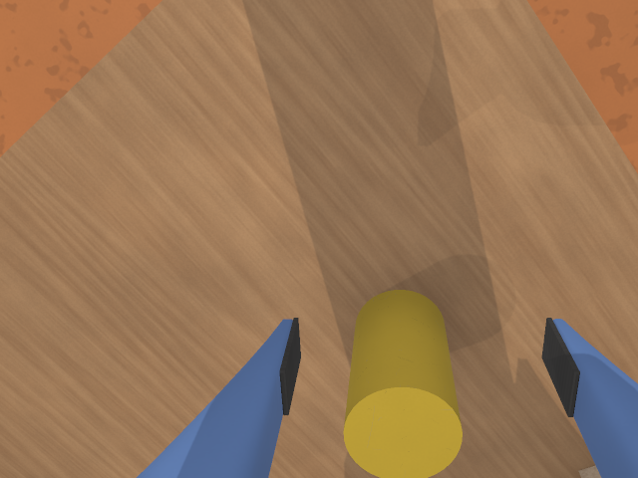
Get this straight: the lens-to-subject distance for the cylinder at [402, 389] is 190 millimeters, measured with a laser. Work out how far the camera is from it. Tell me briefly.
That's 190 millimeters.
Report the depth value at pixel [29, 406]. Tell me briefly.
That's 302 millimeters.
